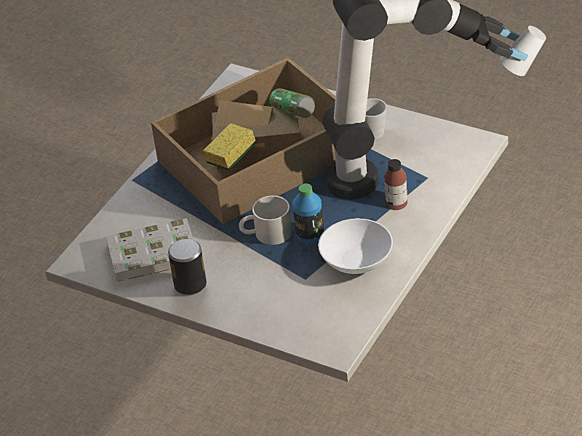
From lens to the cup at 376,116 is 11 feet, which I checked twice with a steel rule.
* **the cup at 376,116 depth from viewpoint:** 11 feet
